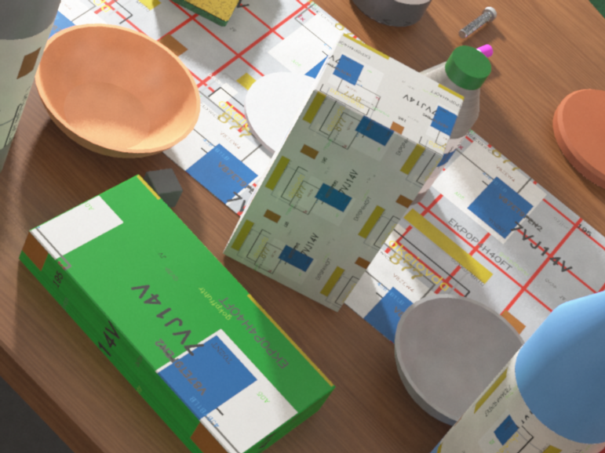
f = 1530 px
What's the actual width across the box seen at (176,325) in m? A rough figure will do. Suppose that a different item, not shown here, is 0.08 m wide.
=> 0.1 m
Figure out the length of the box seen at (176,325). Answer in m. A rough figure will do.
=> 0.2 m
